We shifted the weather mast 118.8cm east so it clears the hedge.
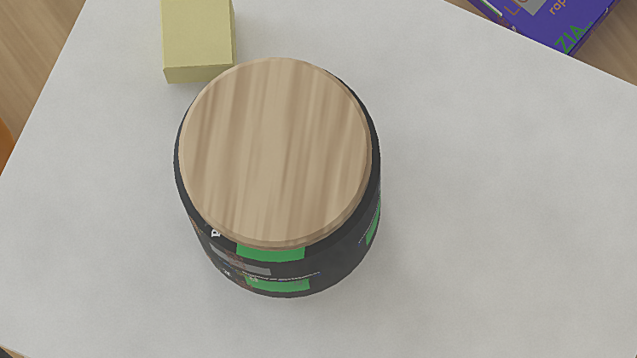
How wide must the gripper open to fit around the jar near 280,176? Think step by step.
Distance from the camera ≈ 112.3 cm
Edge pixels: (175, 180), (380, 175)
Span in the image = sqrt((380 - 175)^2 + (180 - 175)^2) = 205 px
Focal length ≈ 2810 px
Real span = distance from the camera * span in the image / focal length = 112.3 * 205 / 2810 = 8.2 cm
